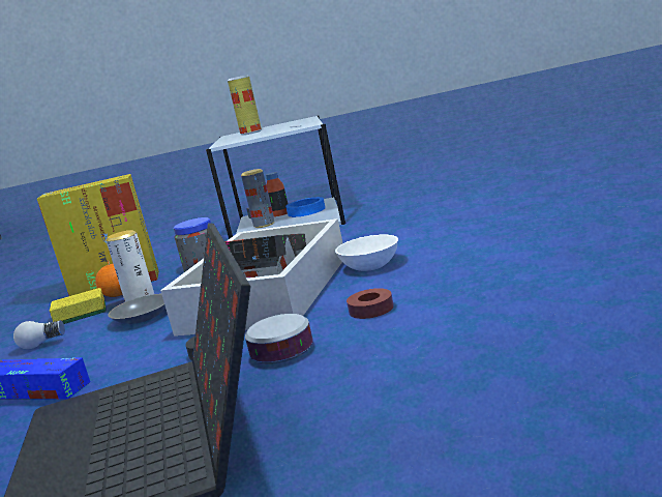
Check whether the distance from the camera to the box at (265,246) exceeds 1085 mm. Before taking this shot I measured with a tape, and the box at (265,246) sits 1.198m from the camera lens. Yes
